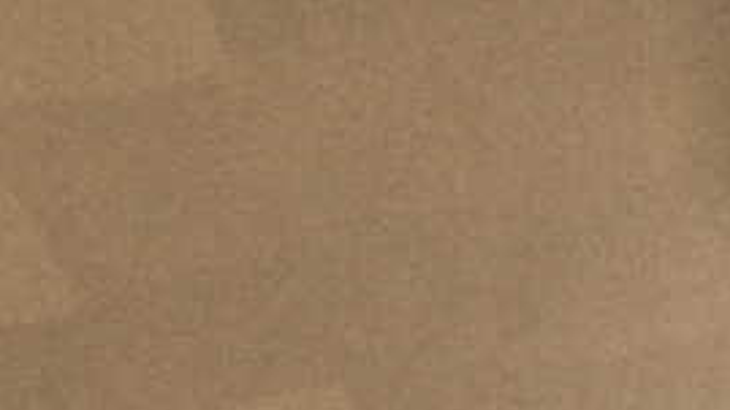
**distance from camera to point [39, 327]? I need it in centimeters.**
22.6 cm

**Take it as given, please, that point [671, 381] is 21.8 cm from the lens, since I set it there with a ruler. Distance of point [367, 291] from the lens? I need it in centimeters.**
21.6 cm

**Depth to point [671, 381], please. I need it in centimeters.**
21.8 cm

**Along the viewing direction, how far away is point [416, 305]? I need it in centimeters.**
21.6 cm

